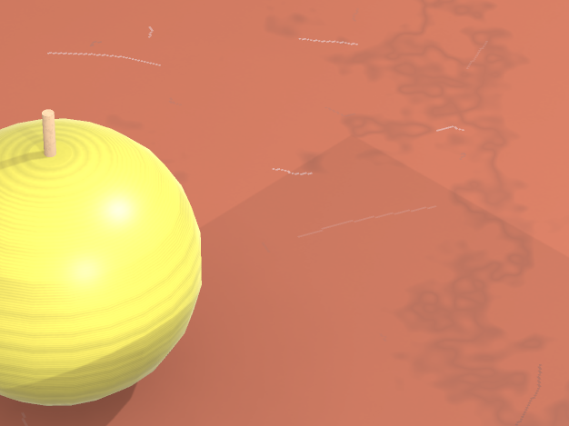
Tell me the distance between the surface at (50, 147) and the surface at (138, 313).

My estimate is 4 cm.

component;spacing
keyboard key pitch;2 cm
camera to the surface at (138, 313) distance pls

Maybe 62 cm.

